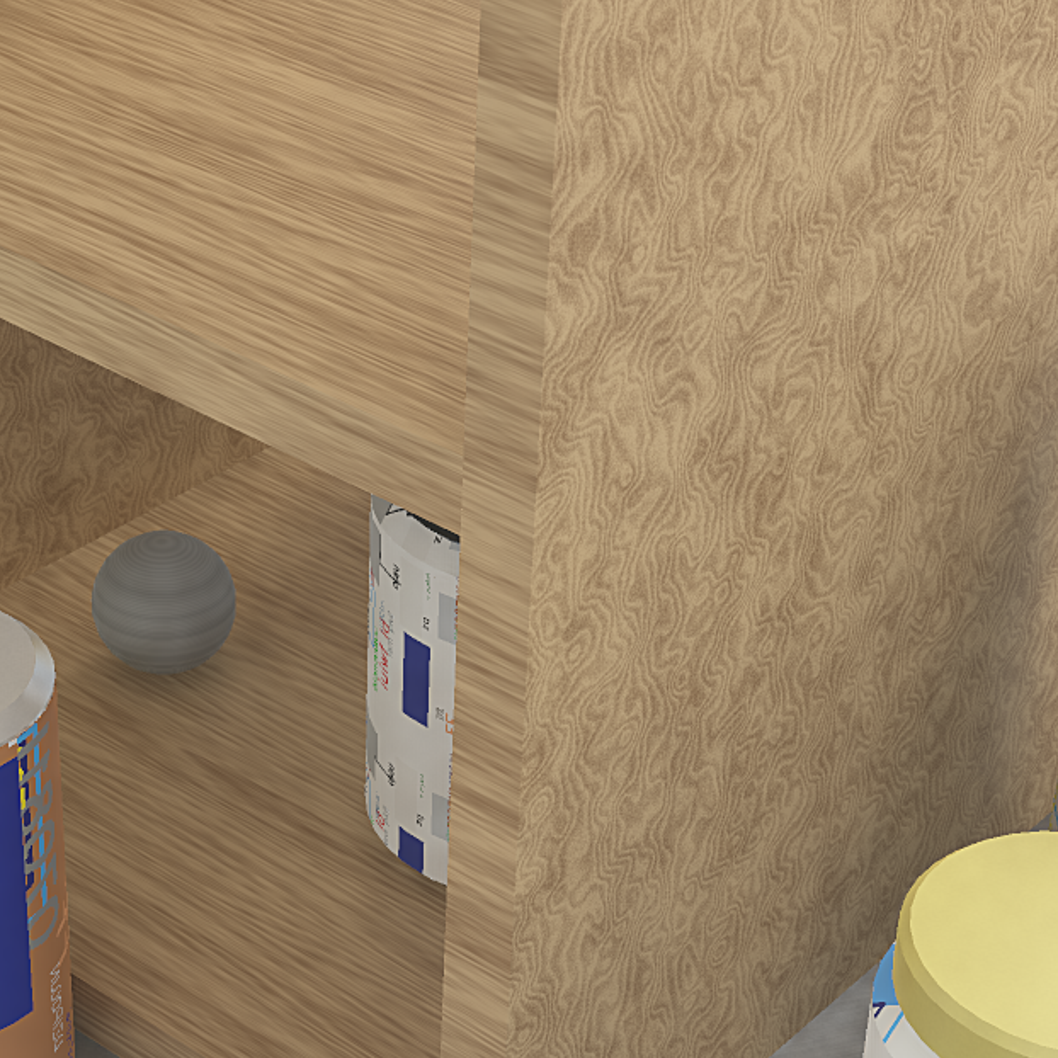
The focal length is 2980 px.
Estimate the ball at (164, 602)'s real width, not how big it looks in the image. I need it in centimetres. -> around 3.9 cm
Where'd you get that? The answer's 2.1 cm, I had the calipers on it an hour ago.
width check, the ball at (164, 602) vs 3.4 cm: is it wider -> nope
